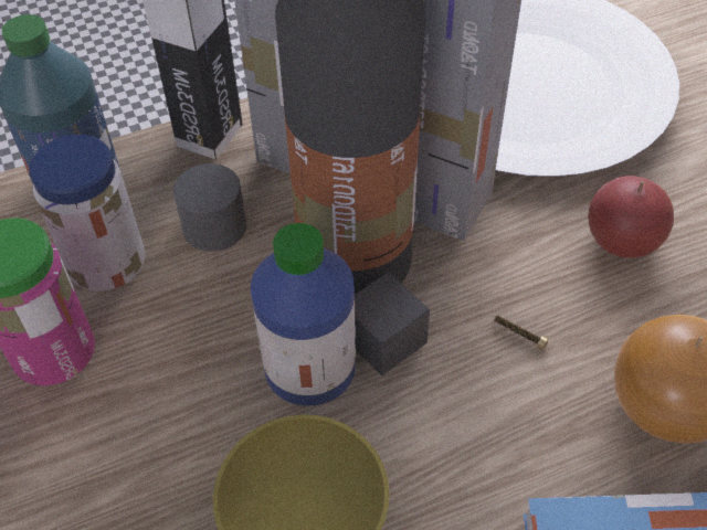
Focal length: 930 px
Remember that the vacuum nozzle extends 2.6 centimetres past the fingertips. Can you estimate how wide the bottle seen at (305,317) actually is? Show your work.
Depth ≈ 59.0 cm
Opposite edges: (256, 315), (354, 313)
Span in pixels = √((354 - 256)² + (315 - 313)²) = 98 px
Real span = depth · span in pixels / focal length = 59.0 · 98 / 930 = 6.2 cm
